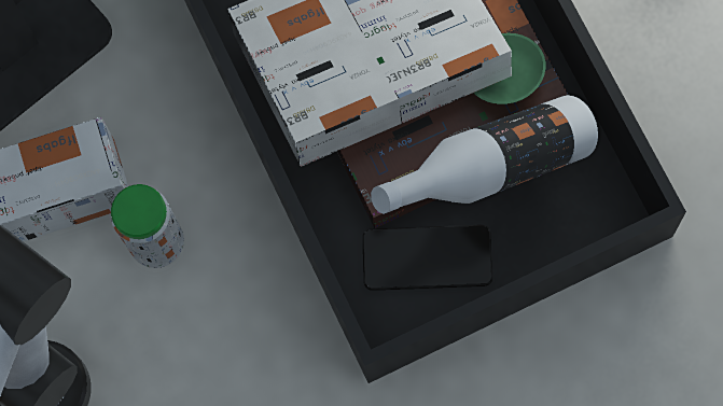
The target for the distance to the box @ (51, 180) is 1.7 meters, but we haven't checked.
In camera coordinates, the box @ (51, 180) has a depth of 2.13 meters.
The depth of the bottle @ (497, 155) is 2.03 meters.
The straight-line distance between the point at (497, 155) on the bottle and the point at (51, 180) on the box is 0.52 meters.
